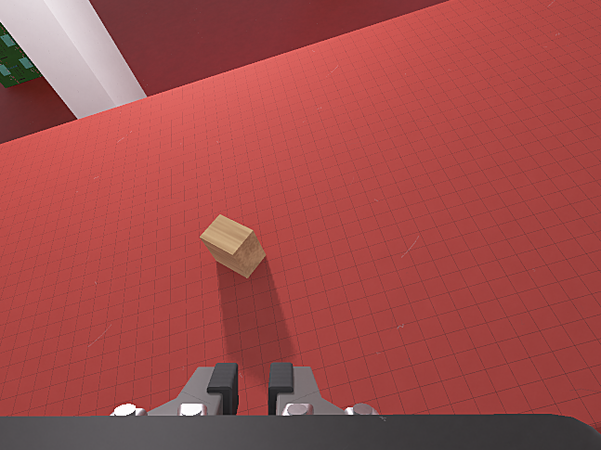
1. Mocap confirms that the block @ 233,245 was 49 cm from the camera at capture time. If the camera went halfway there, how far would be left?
24.5 cm
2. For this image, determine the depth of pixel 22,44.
Approx. 150.8 cm
